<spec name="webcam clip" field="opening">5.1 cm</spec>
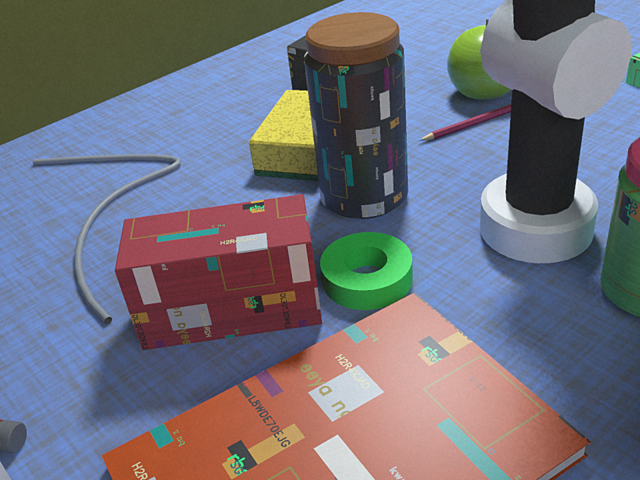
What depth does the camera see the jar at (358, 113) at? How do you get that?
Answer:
Real size ≈ 7.4 cm
Edges: (310, 118), (405, 113)
Apparent size = √((405 - 310)² + (118 - 113)²) = 95 px
Focal length ≈ 730 px
Distance from the camera = focal length · real size / apparent size = 730 · 7.4 / 95 = 56.9 cm
